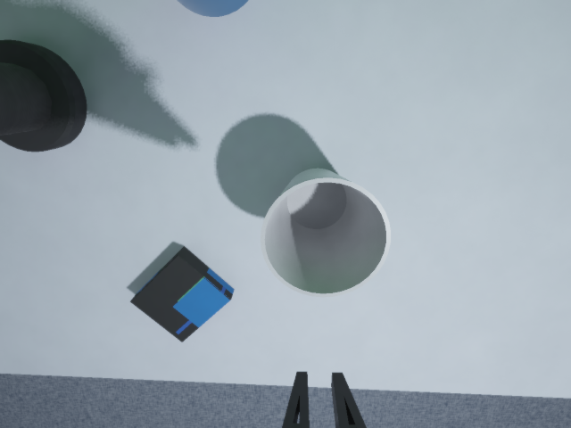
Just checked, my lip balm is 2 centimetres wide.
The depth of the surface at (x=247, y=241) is 34 centimetres.
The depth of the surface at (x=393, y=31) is 27.4 centimetres.
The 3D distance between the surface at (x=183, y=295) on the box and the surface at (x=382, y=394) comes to 117.5 centimetres.
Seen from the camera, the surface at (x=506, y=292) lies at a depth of 35.2 centimetres.
